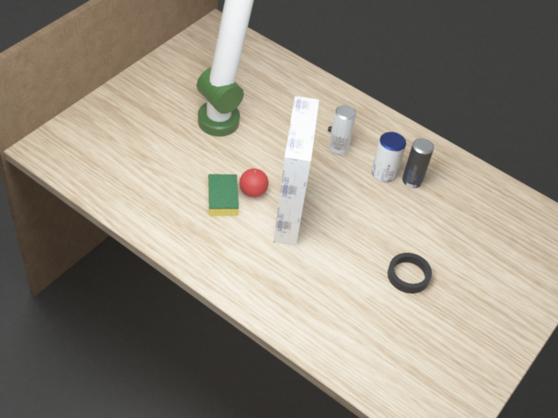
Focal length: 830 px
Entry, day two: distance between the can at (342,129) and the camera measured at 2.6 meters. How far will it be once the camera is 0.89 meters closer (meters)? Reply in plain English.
That comes to 1.71 meters.

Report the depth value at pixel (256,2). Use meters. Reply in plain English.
It's 4.47 meters away.

